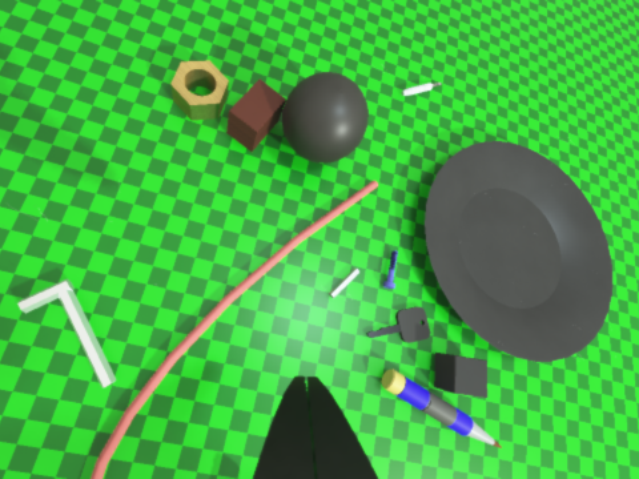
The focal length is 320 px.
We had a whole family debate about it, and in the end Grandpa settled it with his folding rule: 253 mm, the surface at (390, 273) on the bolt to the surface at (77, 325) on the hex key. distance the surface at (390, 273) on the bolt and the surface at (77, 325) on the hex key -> 253 mm
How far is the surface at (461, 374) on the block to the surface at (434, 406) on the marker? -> 34 mm
